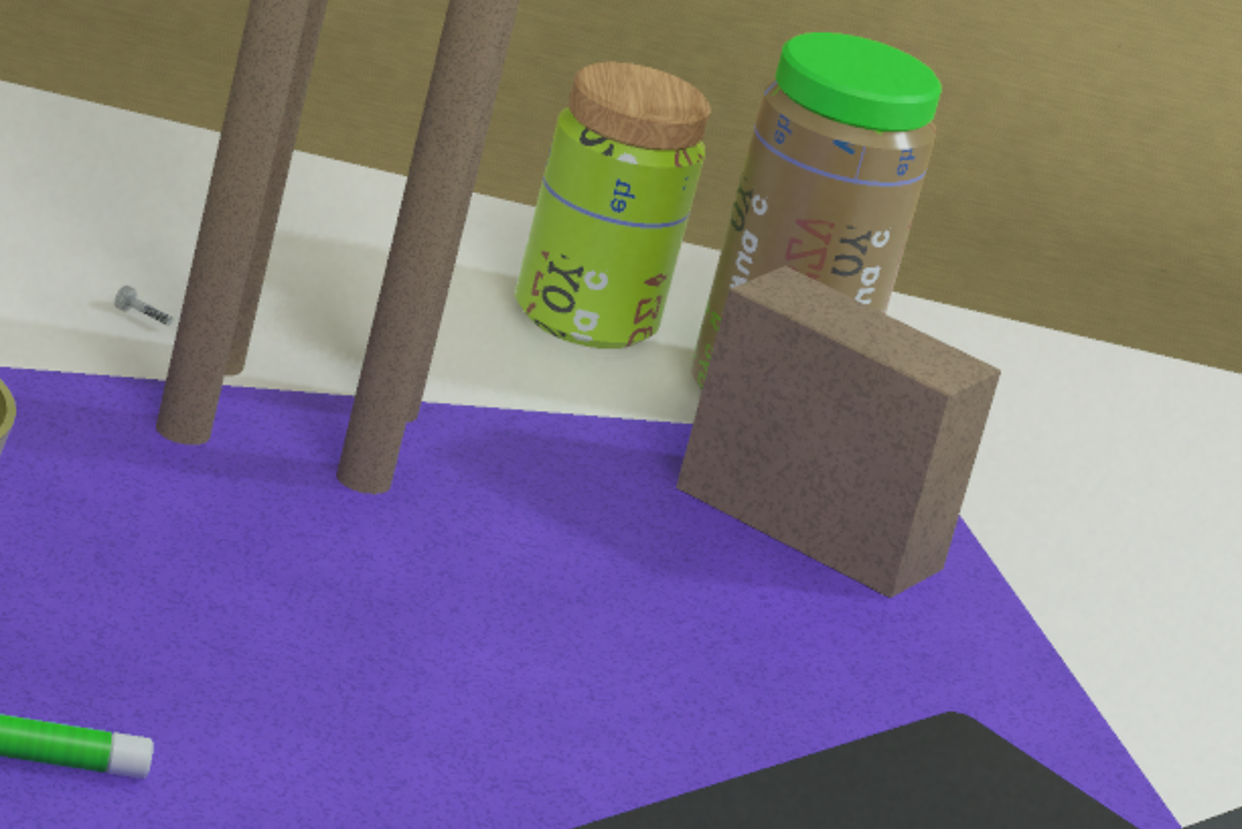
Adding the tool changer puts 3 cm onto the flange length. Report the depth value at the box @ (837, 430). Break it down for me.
Actual size: about 10.6 cm
Edges: (707, 369), (966, 494)
Size in pixels = sqrt((966 - 707)^2 + (494 - 369)^2) = 288 px
Focal length: about 4620 px
Distance from the camera = focal length * actual size / size in pixels = 4620 * 10.6 / 288 = 170.0 cm
